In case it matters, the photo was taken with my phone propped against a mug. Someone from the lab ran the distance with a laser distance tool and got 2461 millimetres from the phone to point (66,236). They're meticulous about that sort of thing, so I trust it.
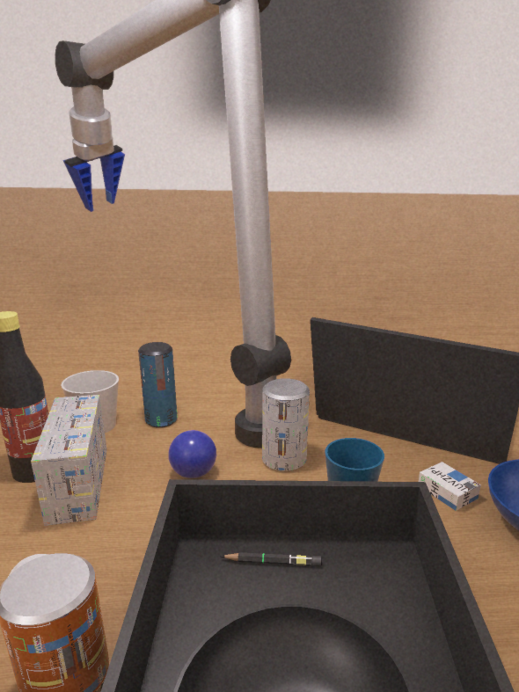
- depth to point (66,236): 2461 millimetres
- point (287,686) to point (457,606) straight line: 162 millimetres
